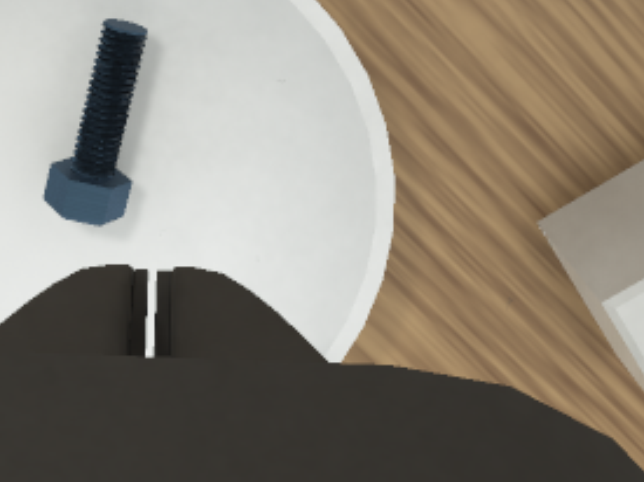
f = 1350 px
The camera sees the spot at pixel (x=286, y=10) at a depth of 8 inches.
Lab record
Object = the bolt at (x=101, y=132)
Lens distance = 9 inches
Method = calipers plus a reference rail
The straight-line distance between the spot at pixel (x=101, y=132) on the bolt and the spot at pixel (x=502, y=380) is 4 inches.
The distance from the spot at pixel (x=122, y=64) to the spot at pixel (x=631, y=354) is 4 inches.
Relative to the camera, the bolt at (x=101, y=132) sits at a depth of 9 inches.
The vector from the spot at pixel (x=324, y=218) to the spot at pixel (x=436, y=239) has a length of 1 inch.
